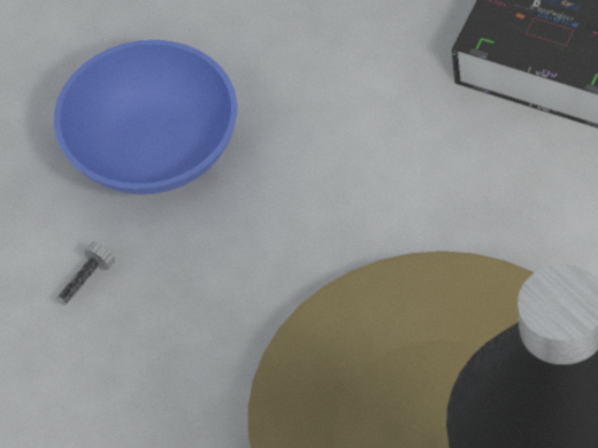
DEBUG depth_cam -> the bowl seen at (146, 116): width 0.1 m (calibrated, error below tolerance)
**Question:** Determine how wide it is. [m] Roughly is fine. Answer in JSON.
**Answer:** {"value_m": 0.1}

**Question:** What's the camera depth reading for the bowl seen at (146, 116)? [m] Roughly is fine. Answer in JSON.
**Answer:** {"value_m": 1.5}

